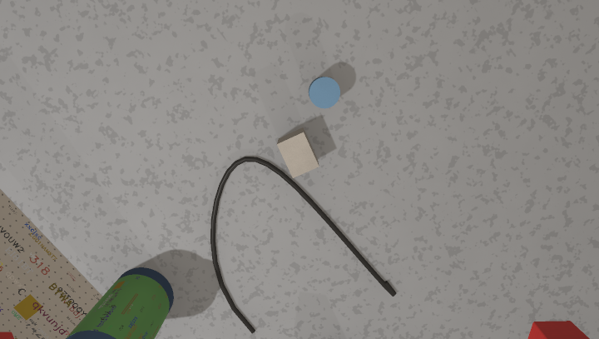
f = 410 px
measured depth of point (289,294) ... 40.9 cm
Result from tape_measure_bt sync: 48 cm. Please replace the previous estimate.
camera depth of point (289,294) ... 48 cm
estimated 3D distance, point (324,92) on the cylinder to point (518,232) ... 26.9 cm
